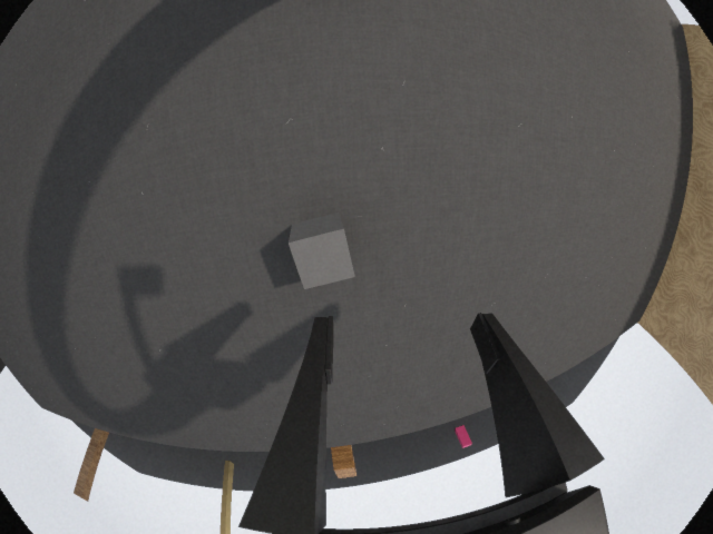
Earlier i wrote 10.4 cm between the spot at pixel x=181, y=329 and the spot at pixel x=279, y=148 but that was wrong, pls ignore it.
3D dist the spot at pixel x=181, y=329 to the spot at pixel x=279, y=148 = 19.1 cm
